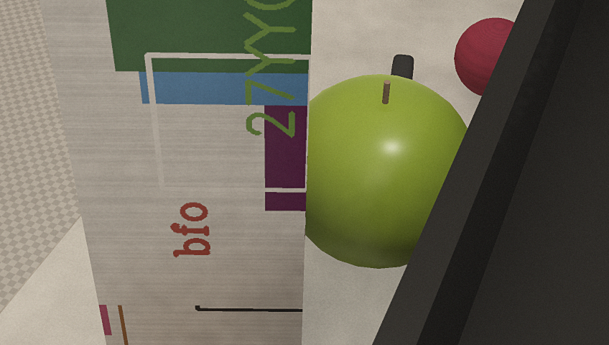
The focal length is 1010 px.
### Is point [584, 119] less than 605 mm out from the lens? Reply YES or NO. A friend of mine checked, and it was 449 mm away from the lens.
YES

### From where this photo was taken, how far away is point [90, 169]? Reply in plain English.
256 mm from the camera.

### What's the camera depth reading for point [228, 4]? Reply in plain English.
That's 221 mm.

